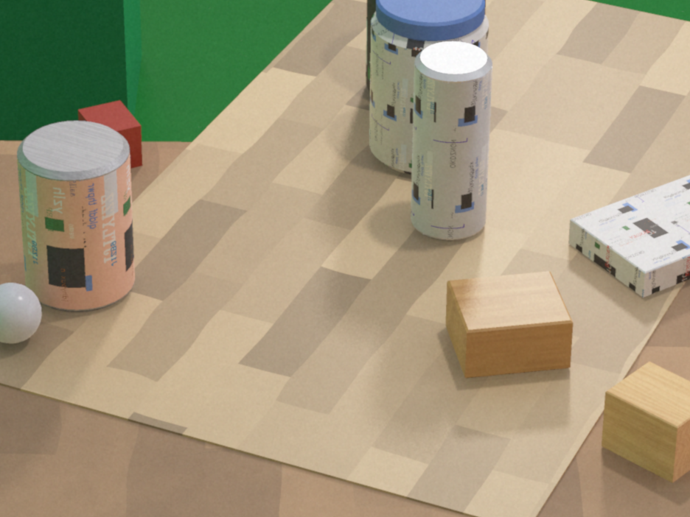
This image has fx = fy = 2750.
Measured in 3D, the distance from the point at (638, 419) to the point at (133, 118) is 0.5 m.
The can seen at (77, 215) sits 1.79 m from the camera.
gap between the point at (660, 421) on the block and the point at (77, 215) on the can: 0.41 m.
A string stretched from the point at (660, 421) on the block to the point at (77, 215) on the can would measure 0.41 m.
